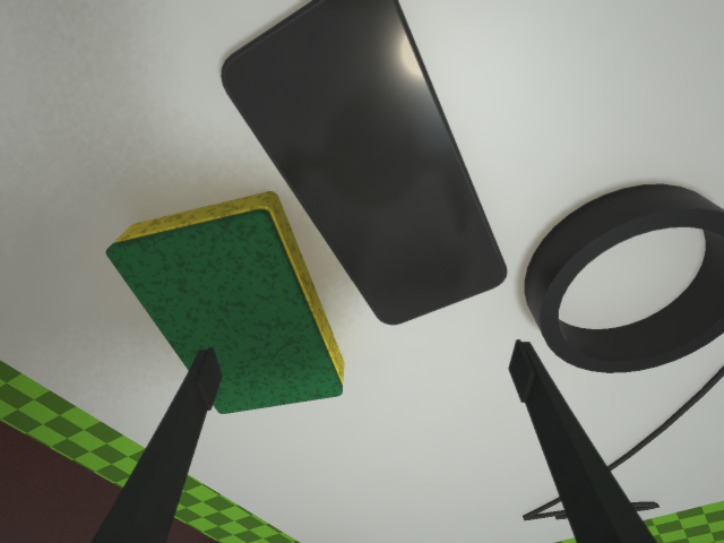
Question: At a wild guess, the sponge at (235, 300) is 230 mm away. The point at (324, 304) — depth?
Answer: 221 mm

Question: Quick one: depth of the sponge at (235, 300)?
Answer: 189 mm

